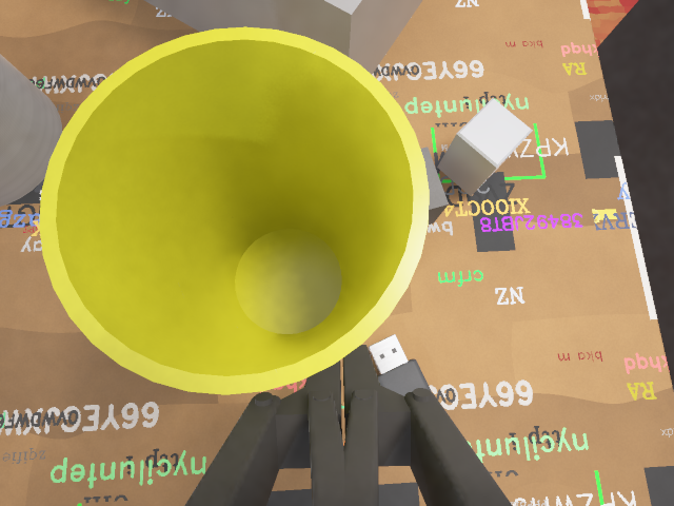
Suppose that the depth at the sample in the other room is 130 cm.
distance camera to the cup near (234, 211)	15 cm.
